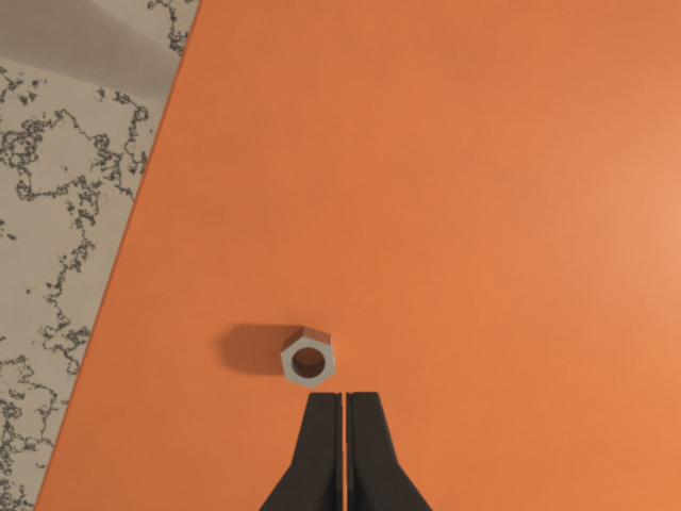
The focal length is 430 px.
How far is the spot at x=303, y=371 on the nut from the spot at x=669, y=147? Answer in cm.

16

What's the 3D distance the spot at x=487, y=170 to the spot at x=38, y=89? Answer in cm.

98.4

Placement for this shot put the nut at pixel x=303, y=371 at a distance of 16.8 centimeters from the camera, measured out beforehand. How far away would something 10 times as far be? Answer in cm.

168

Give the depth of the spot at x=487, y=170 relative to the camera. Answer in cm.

15.7

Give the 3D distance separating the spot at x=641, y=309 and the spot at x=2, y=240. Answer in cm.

111.7

